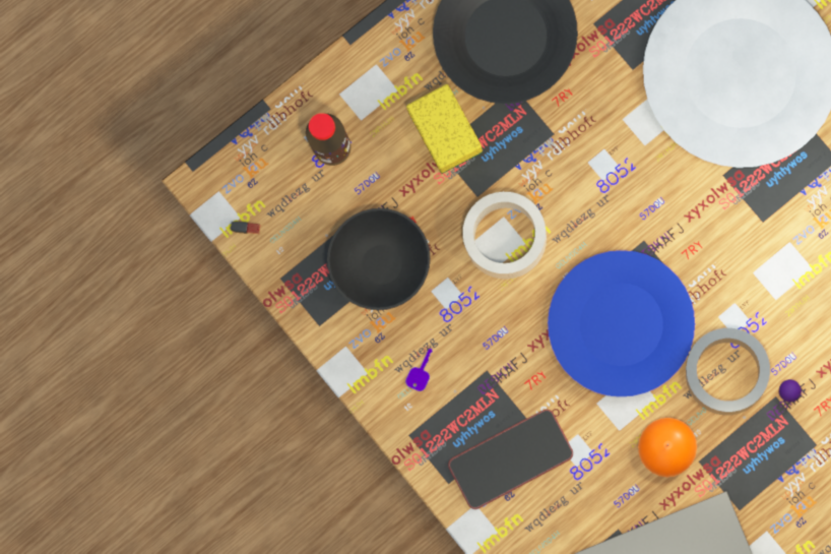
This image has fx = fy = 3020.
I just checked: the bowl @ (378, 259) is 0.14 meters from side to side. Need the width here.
It's 0.14 meters, as stated.
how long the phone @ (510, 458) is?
0.16 meters end to end.
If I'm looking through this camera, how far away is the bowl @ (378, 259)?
It's 4.16 meters away.
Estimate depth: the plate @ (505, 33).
4.22 meters.
